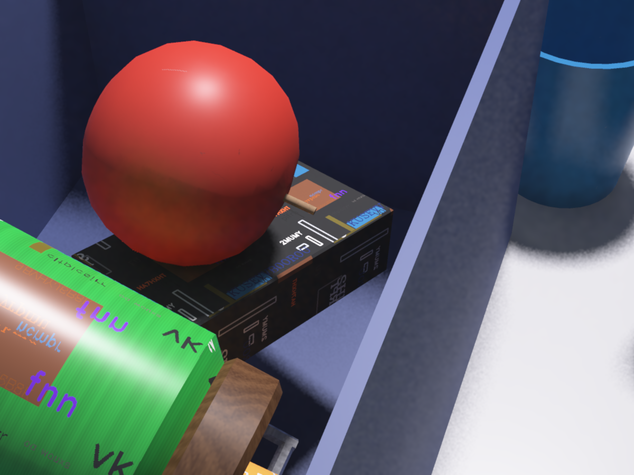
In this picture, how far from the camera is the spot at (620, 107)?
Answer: about 47.2 centimeters
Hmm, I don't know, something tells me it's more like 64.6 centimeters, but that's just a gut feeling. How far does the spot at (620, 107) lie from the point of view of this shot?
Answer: about 47.2 centimeters
